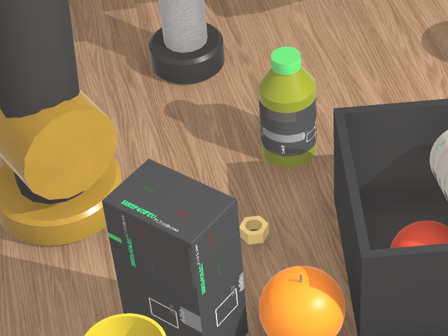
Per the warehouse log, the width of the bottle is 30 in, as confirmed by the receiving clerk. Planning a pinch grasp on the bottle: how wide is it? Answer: It looks closer to 2 in, so I'd double-check that 30 in.
